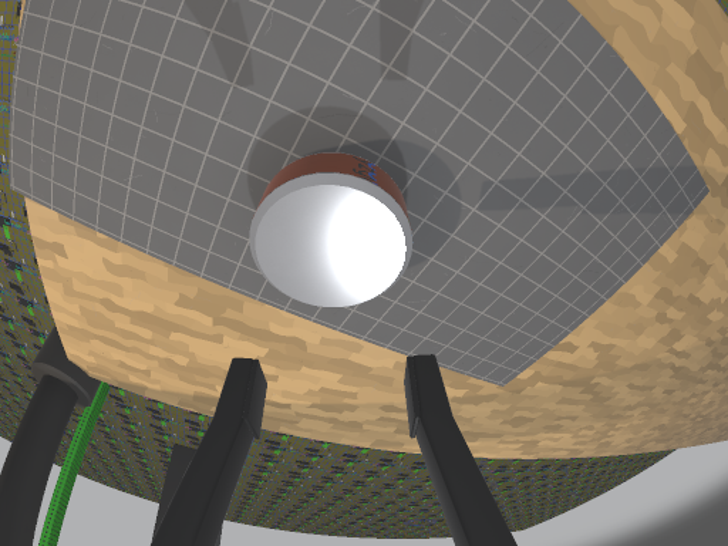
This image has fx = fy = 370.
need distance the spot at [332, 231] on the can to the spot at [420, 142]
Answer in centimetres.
about 6.6 centimetres
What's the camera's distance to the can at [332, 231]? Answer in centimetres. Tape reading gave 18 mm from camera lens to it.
About 17.8 centimetres, going by the photo. Is 18 mm a typo?
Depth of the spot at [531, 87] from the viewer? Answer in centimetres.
about 16.3 centimetres
